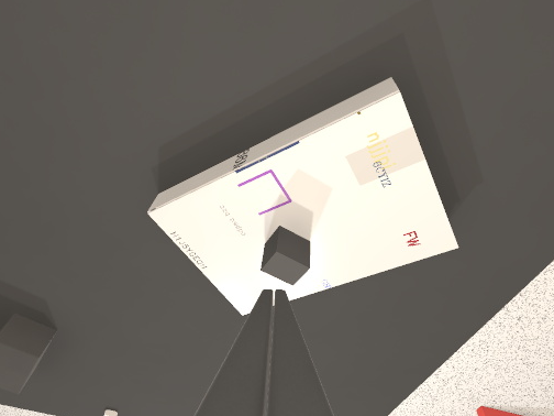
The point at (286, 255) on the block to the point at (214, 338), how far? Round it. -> 19 cm
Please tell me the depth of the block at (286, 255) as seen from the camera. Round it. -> 22 cm
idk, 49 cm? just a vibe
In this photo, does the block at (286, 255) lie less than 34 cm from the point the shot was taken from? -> yes
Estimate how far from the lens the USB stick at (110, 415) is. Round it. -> 48 cm
